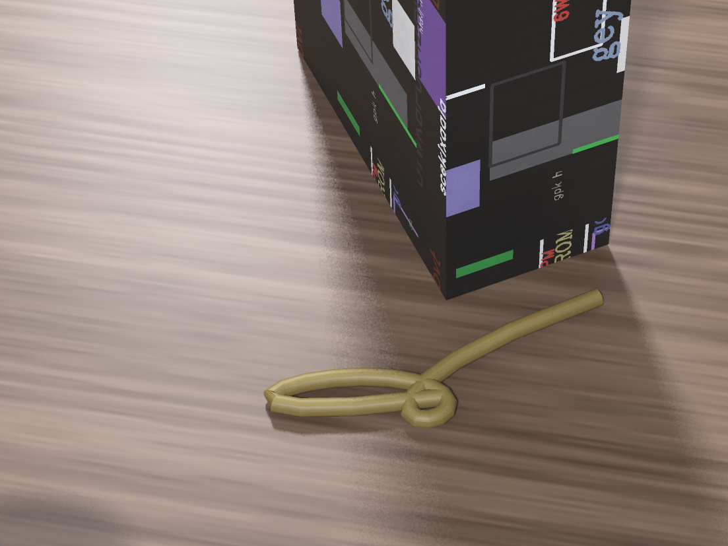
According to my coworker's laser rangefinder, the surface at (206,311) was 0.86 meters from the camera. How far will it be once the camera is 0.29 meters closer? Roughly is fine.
Going by the figure you gave, it's 0.57 meters.
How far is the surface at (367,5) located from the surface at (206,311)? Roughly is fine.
Straight line: 0.15 meters.
